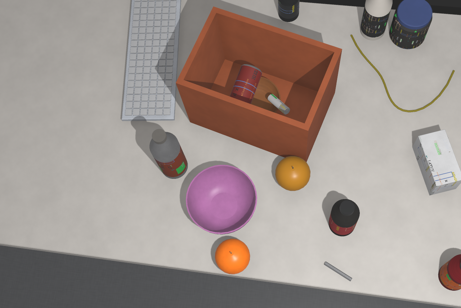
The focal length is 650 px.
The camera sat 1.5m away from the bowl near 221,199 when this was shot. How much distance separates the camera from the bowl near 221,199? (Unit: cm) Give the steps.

Depth = 150.0 cm (given)
Answer: 150.0 cm
